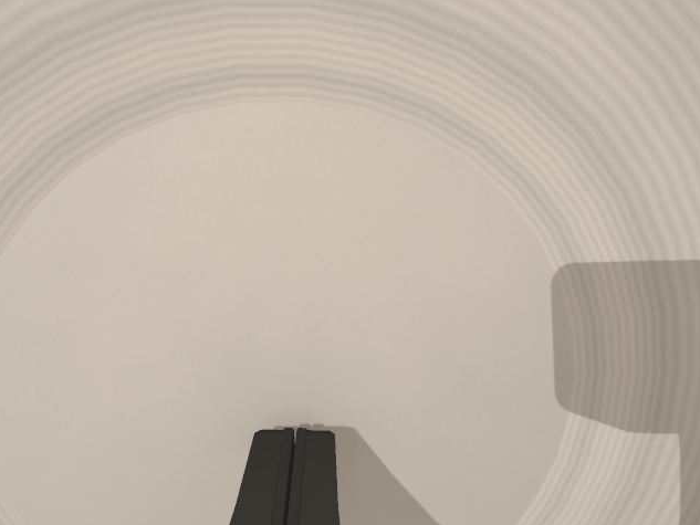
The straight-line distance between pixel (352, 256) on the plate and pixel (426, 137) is 2.7 cm.
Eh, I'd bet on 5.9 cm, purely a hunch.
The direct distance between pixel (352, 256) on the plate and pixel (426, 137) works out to 2.7 cm.
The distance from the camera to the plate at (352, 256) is 10.3 cm.
